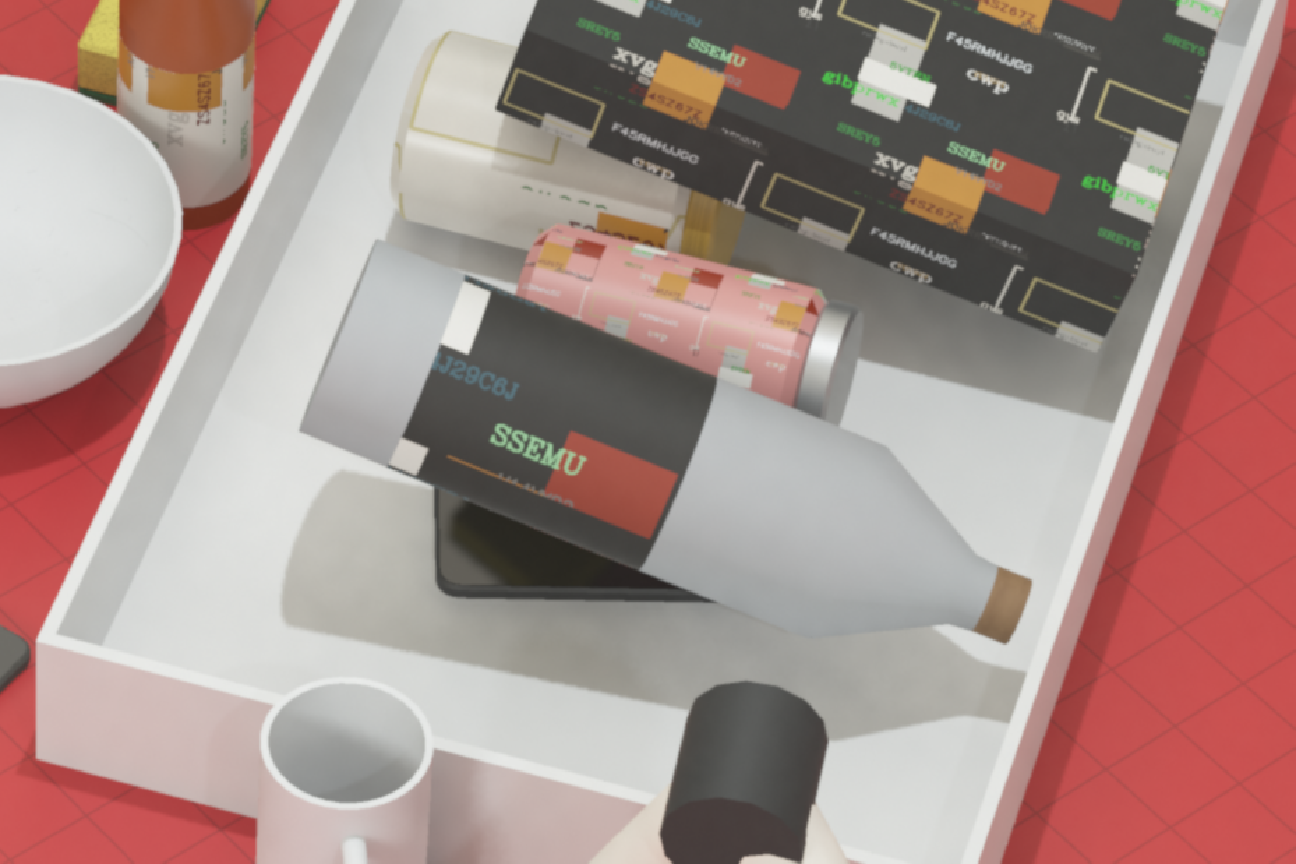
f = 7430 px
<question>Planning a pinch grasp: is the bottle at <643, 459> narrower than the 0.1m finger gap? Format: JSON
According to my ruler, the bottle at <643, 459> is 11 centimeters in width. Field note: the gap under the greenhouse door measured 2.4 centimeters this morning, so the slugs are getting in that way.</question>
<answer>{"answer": false}</answer>
